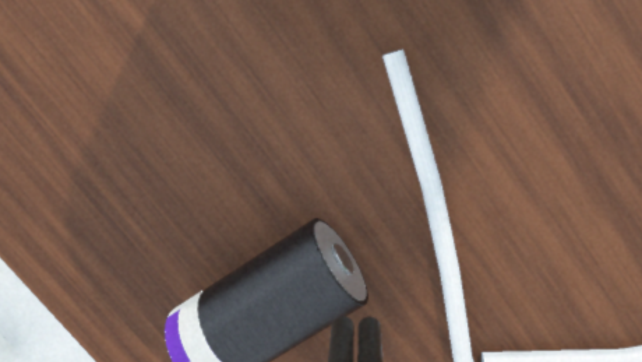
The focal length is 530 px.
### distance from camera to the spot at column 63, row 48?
18.5 centimeters.

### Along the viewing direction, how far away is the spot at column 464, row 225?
Around 18.4 centimeters.

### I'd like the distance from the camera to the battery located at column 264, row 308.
Close to 16.5 centimeters.

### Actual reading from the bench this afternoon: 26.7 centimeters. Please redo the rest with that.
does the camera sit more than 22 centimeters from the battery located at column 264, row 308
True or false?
True.

